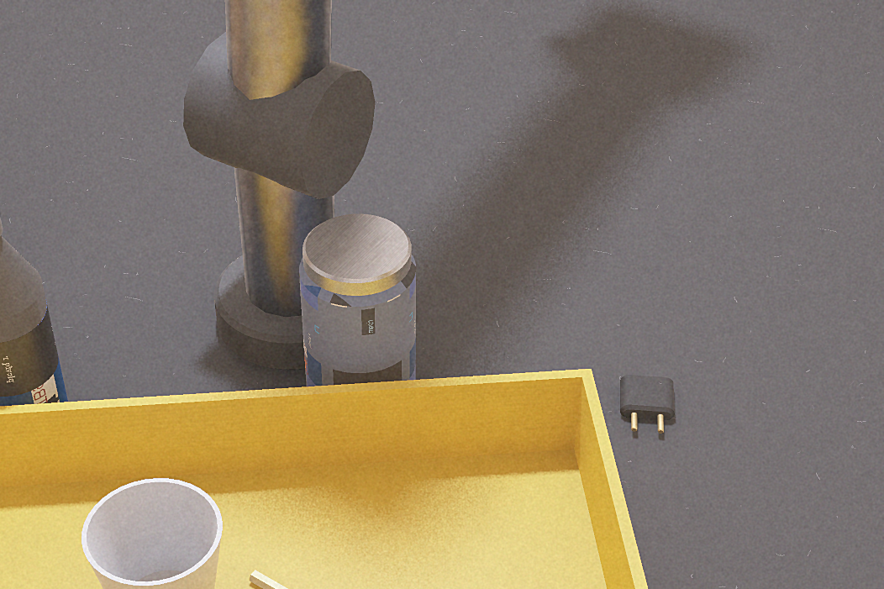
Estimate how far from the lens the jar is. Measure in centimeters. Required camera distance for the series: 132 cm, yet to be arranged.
103 cm.
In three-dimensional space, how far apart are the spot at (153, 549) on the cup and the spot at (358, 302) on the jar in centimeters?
21 cm.
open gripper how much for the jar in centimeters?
8 cm.
